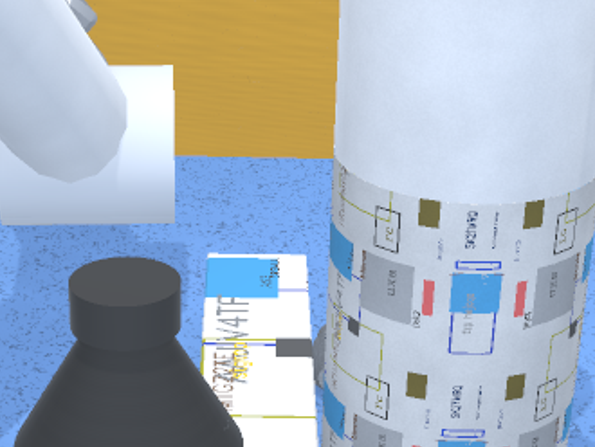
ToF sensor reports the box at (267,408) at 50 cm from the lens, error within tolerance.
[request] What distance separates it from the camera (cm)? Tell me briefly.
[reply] No need to estimate: it's 50 cm.
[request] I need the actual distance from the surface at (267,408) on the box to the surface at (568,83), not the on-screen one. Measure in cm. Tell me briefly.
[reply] Straight line: 15 cm.
